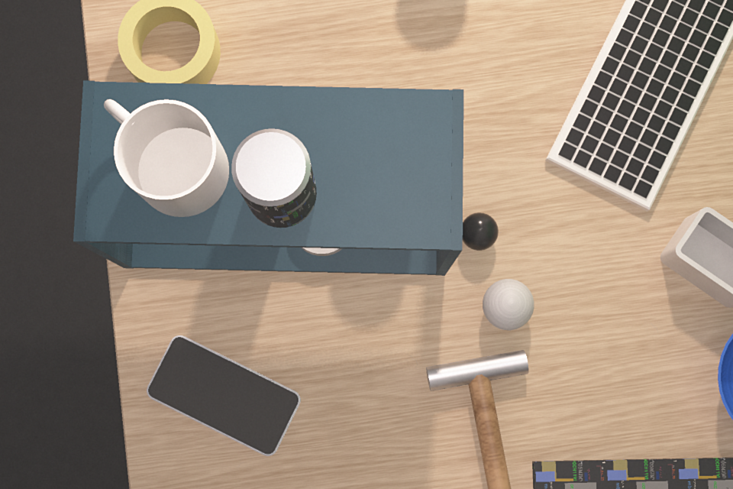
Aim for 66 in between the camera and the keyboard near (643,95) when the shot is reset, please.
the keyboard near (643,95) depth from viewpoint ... 47.8 in
